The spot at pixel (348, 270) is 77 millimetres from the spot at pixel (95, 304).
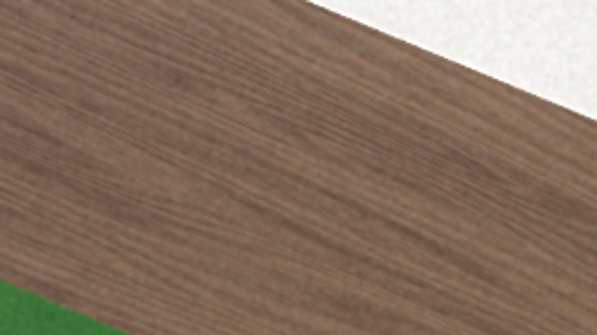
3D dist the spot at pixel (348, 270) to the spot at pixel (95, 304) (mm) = 77
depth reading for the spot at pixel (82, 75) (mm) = 353
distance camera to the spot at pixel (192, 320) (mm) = 396
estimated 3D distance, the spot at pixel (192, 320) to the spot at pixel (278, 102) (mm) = 79
